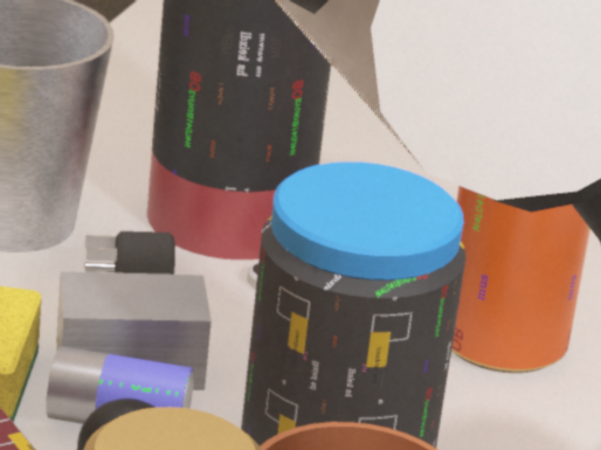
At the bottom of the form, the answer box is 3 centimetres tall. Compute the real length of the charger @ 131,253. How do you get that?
Distance from the camera ≈ 115.7 cm
Opposite edges: (86, 251), (174, 253)
Span in the image = √((174 − 86)² + (253 − 251)²) = 88 px
Focal length ≈ 2340 px
Actual span = distance from the camera × span in the image ÷ focal length = 115.7 × 88 ÷ 2340 = 4.4 cm
